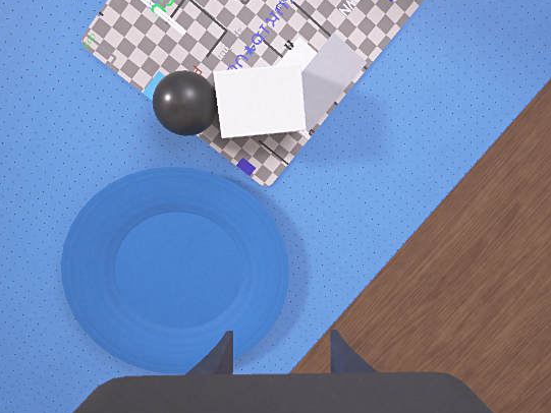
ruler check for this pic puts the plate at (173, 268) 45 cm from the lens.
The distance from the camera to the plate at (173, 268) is 45 cm.
